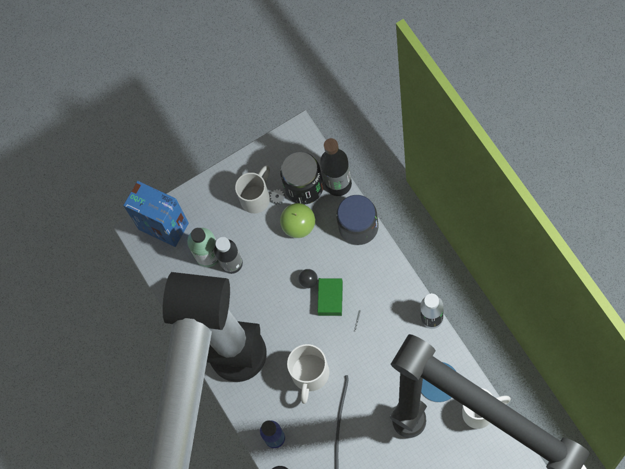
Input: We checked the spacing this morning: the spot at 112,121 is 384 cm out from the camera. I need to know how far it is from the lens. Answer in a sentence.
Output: That's 384 cm.
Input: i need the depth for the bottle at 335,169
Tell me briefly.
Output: Depth: 275 cm.
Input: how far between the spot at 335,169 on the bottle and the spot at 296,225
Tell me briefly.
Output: Straight line: 14 cm.
